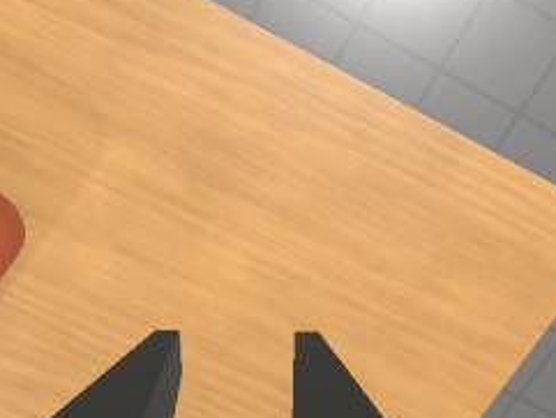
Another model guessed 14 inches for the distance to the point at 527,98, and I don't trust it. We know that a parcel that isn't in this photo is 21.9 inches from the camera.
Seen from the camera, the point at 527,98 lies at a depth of 13.6 inches.
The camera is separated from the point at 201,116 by 14.1 inches.
